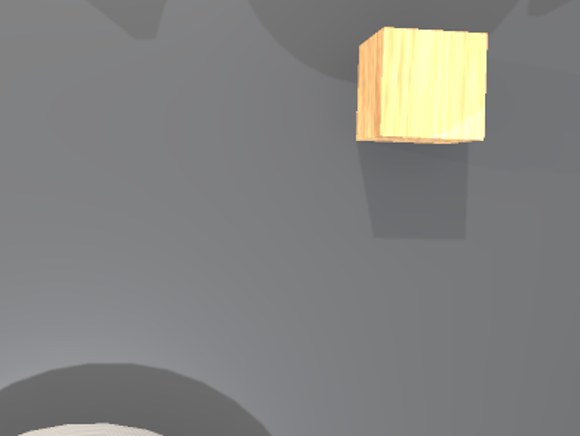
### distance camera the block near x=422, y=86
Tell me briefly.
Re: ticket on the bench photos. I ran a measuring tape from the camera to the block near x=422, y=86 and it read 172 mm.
In camera coordinates, the block near x=422, y=86 has a depth of 172 mm.

